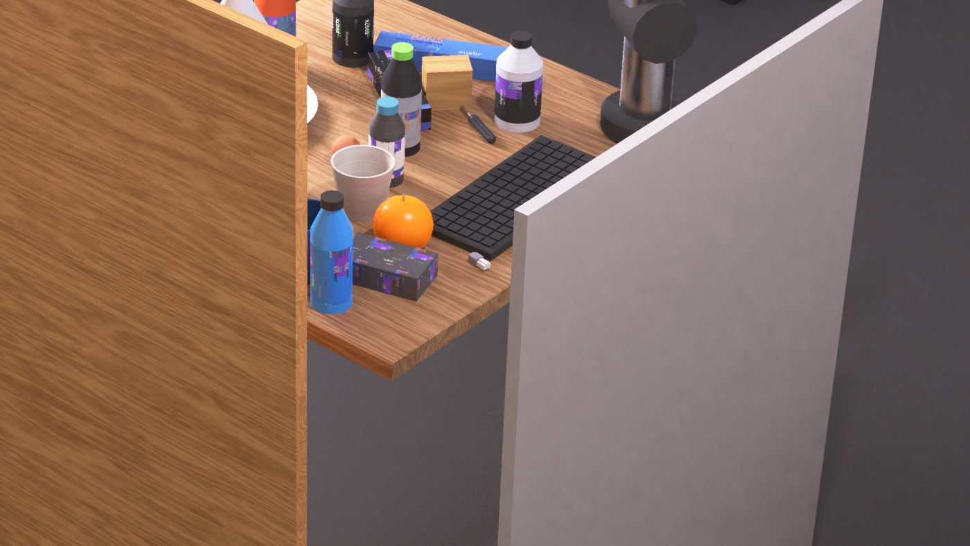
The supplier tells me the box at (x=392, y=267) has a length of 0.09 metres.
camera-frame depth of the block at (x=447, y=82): 3.25 metres
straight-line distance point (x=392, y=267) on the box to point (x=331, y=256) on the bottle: 0.09 metres
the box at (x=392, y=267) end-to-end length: 0.09 metres
